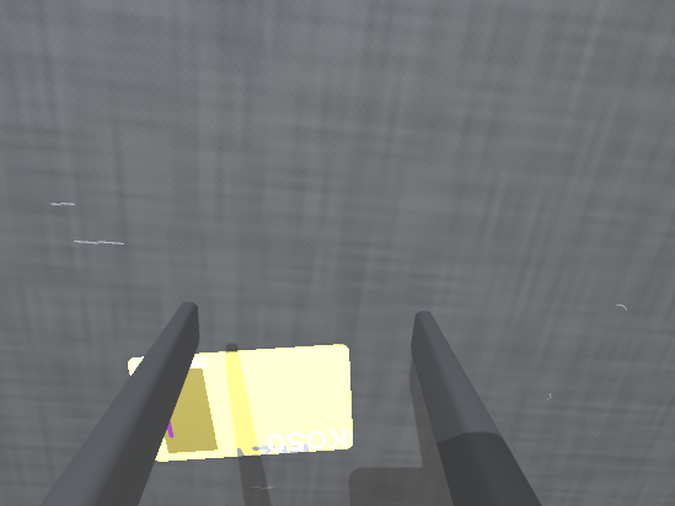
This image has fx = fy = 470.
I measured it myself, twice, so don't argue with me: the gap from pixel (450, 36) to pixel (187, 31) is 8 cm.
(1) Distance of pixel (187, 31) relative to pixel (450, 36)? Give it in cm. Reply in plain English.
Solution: I get 8 cm.
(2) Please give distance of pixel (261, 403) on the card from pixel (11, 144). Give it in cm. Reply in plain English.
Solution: I get 13.2 cm.
